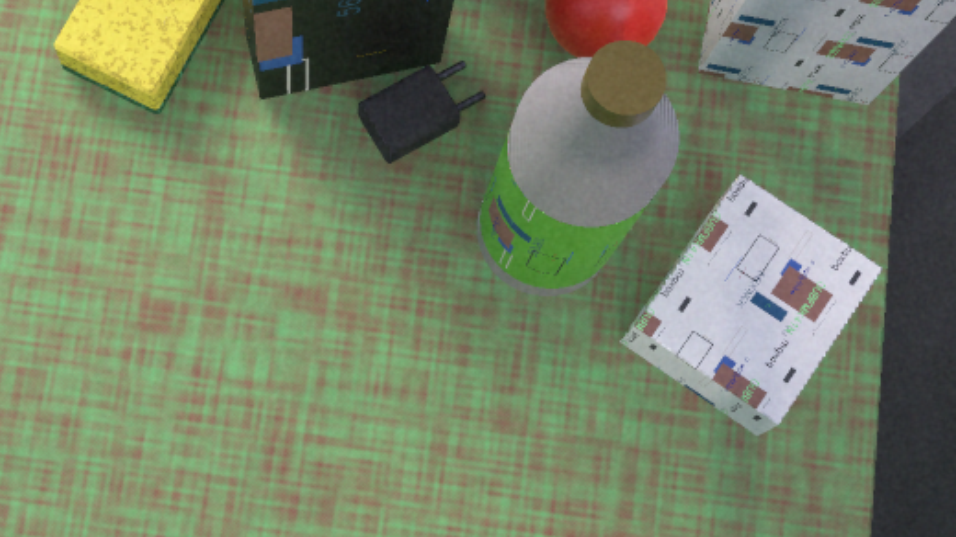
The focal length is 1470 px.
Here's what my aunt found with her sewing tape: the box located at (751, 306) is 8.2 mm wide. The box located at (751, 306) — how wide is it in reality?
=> I think there's been a mix-up: it looks like 8.2 cm, not 8.2 mm.
